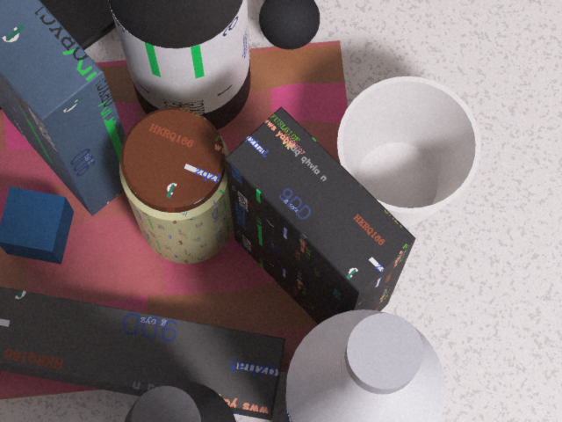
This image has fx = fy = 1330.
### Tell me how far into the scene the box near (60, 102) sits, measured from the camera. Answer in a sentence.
The depth is 66.4 cm.

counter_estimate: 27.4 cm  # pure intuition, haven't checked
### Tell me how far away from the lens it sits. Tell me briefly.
About 66.4 cm.

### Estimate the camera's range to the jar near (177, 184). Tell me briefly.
About 71.1 cm.

